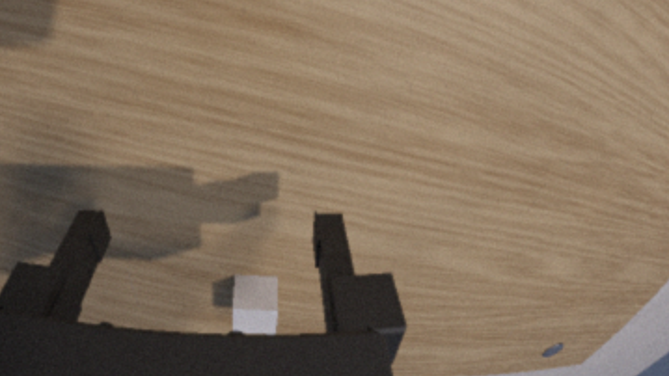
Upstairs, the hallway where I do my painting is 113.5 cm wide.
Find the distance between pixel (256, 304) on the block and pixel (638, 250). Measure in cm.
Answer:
31.6
